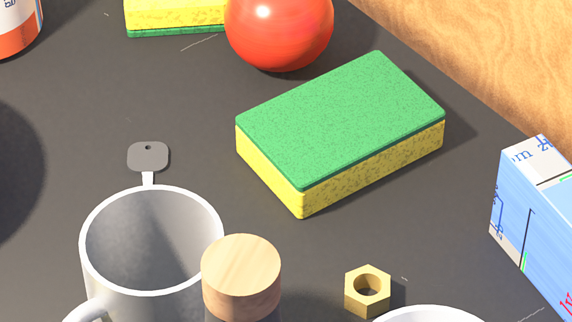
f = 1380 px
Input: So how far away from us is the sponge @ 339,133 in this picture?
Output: about 0.842 m
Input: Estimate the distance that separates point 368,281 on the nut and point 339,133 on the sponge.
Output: about 0.1 m
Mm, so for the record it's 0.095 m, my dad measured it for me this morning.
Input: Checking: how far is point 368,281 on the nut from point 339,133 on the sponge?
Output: 0.095 m
